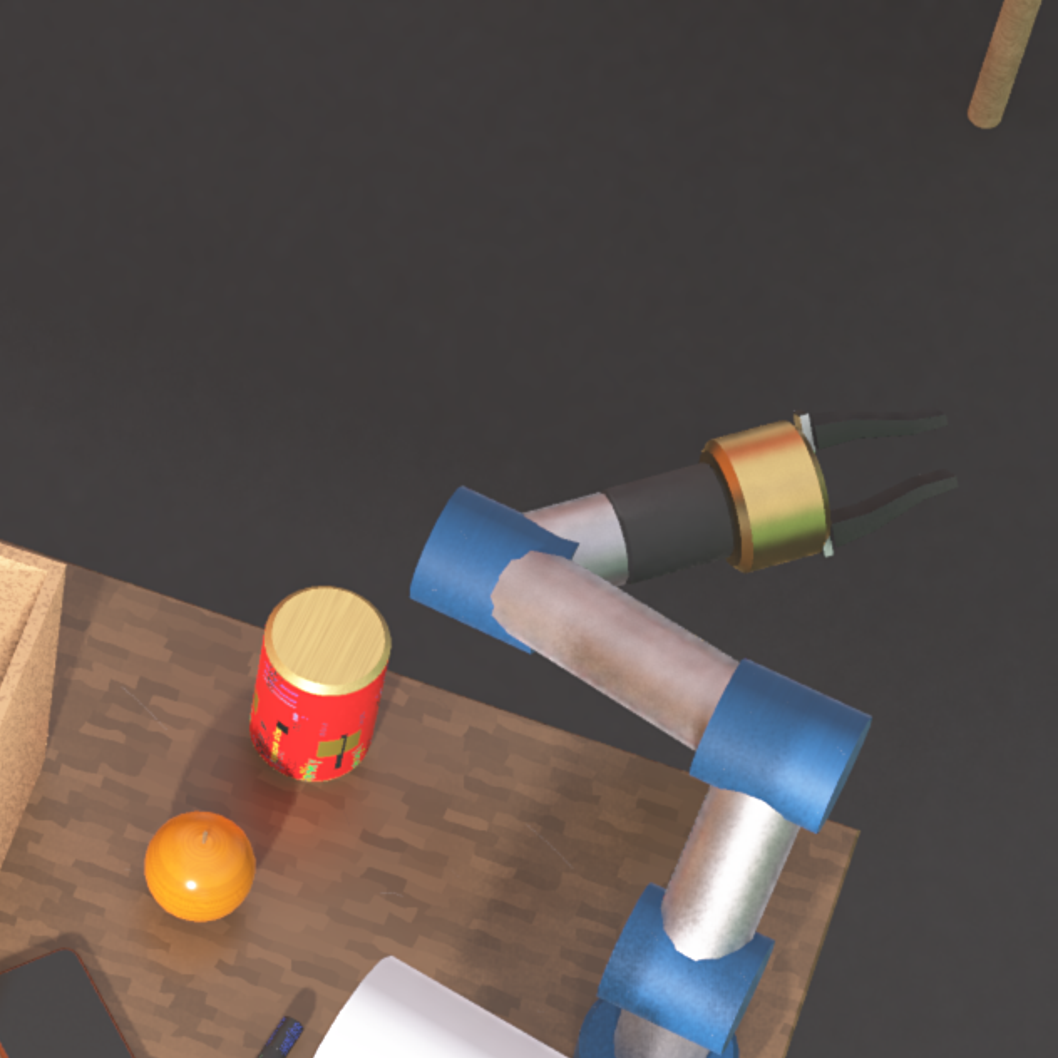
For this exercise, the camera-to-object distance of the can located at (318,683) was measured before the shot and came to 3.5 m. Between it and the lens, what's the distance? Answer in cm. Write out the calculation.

Depth ≈ 350.0 cm (given)
No estimate is needed, so the answer is 350.0 cm.
